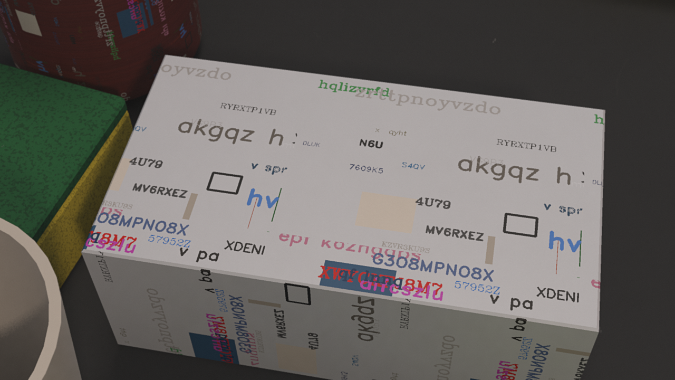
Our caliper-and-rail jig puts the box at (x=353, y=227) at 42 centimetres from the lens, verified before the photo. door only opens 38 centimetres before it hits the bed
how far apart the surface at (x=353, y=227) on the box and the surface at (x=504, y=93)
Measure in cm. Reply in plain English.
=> 20.2 centimetres
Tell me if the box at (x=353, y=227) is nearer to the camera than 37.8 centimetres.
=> no
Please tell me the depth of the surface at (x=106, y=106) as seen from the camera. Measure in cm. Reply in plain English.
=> The camera is 50.9 centimetres from the surface at (x=106, y=106).
